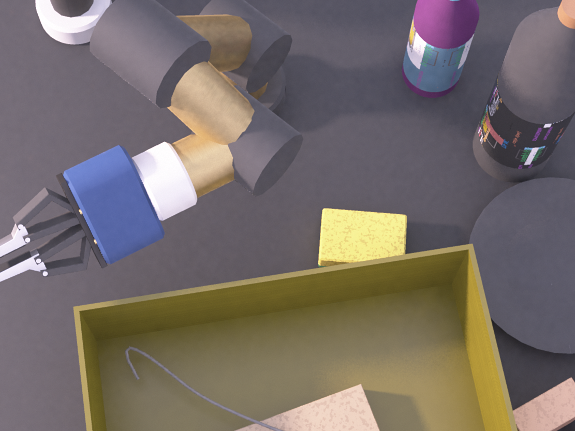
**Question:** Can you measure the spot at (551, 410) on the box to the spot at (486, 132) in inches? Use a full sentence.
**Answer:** The 3D distance between the spot at (551, 410) on the box and the spot at (486, 132) comes to 12.1 inches.

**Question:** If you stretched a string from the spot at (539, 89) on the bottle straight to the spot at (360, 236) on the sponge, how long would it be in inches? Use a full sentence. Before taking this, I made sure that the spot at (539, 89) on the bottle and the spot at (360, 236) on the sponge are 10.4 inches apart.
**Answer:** In the real scene, the spot at (539, 89) on the bottle and the spot at (360, 236) on the sponge are separated by 10.4 inches, point to point.

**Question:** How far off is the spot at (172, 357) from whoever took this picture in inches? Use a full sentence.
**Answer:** Seen from the camera, the spot at (172, 357) lies at a depth of 48.3 inches.

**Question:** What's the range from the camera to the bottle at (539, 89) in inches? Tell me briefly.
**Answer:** The bottle at (539, 89) sits 43.2 inches from the camera.

